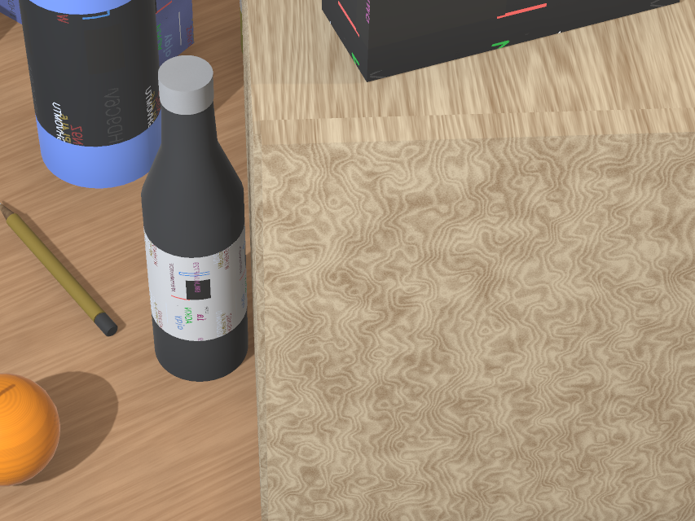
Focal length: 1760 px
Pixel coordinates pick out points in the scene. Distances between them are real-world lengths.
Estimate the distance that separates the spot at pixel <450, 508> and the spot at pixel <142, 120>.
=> approx. 364mm
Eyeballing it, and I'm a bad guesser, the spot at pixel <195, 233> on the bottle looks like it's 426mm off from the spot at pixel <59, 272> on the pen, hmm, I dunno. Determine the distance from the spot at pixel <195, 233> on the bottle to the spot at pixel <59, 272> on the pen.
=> approx. 180mm
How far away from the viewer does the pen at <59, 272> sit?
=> approx. 1156mm
